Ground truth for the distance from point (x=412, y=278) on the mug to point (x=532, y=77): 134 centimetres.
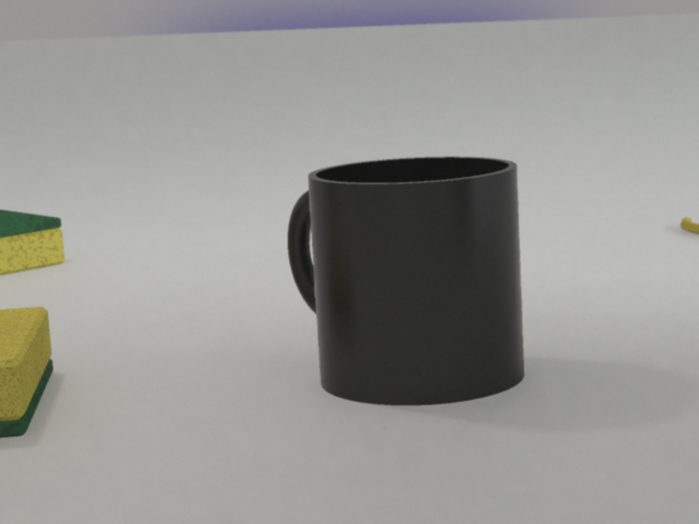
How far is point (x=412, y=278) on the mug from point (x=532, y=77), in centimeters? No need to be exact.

134 centimetres

